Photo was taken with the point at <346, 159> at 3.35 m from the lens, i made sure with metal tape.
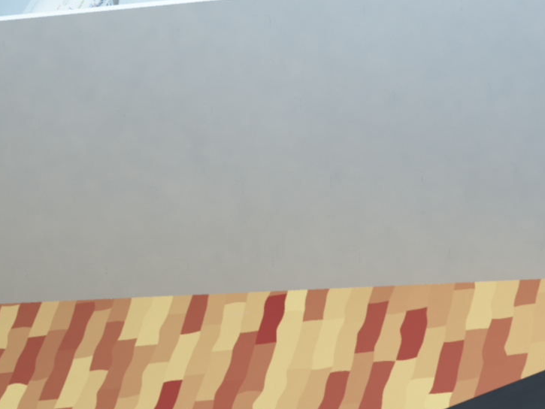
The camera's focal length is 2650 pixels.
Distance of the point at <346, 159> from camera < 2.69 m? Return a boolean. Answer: false
